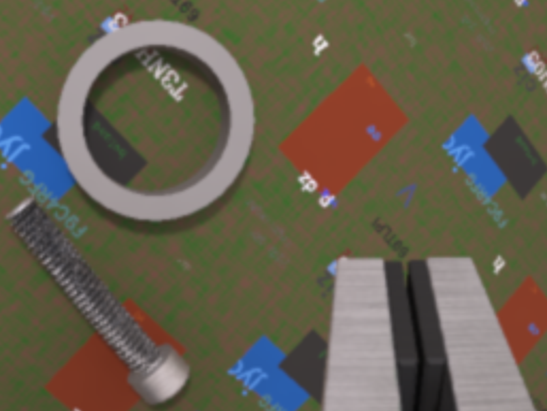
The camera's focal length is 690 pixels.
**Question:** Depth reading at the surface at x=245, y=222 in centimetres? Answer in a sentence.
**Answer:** I'd estimate 38.6 centimetres.

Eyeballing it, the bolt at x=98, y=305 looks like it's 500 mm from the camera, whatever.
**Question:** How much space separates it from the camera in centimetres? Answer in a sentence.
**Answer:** I'd say 34.4 centimetres.

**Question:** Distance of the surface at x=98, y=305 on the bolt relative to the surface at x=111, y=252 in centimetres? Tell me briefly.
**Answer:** Close to 3.4 centimetres.

